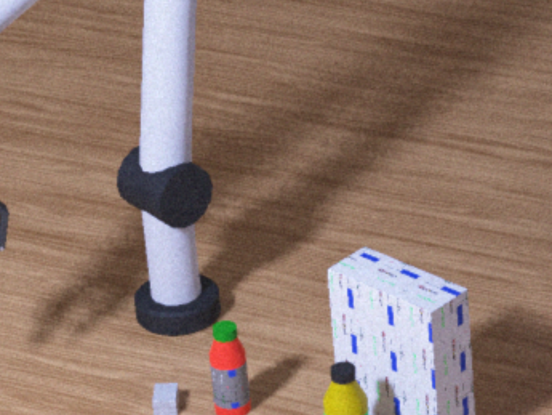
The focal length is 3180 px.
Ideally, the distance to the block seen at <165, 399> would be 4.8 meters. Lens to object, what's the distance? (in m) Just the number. 3.93
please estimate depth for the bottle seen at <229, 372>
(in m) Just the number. 3.89
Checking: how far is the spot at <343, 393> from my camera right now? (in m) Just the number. 3.73
